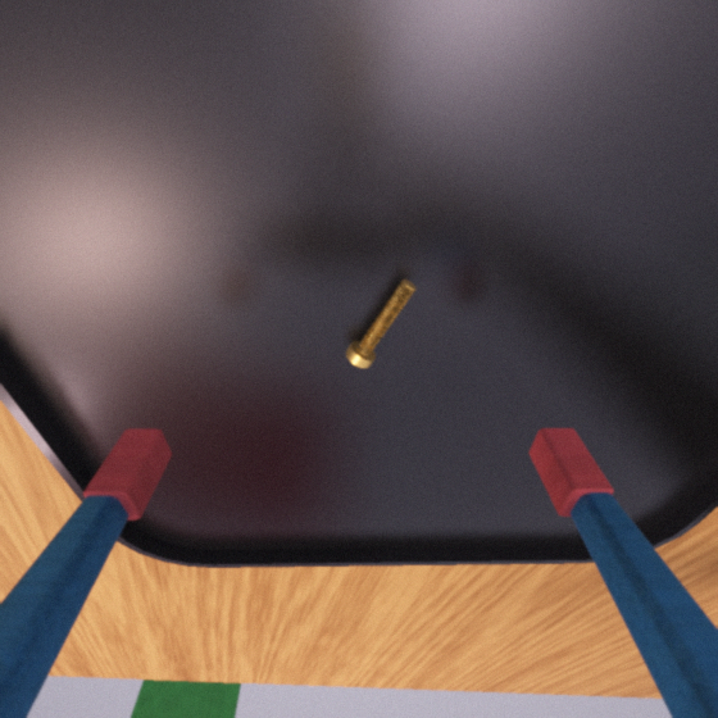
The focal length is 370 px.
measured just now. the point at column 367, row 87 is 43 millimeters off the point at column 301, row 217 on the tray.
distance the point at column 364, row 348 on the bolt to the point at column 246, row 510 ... 158 millimeters.
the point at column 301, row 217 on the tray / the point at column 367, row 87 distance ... 43 millimeters.
